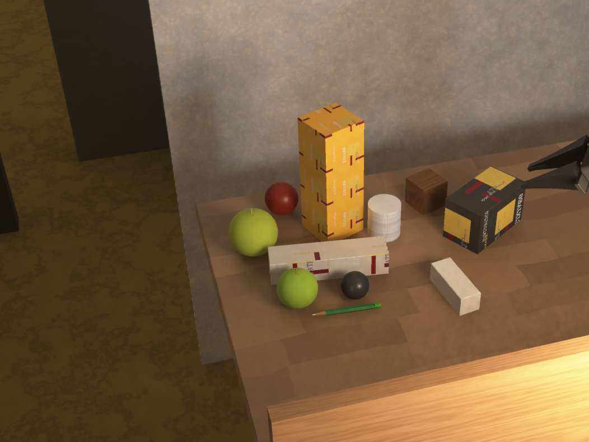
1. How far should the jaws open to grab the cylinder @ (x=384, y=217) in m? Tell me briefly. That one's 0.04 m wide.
From what you told me, 0.04 m.
